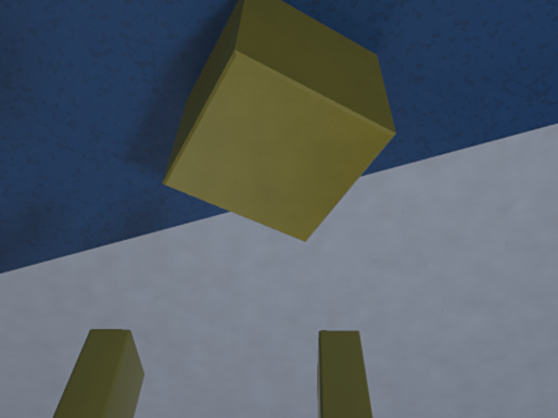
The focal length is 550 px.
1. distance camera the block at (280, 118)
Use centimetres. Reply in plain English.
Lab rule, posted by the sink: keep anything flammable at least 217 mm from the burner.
The depth of the block at (280, 118) is 18.3cm.
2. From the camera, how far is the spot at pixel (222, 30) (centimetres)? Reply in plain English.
The depth at the spot at pixel (222, 30) is 22.8cm.
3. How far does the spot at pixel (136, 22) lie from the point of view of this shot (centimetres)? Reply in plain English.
The depth of the spot at pixel (136, 22) is 22.7cm.
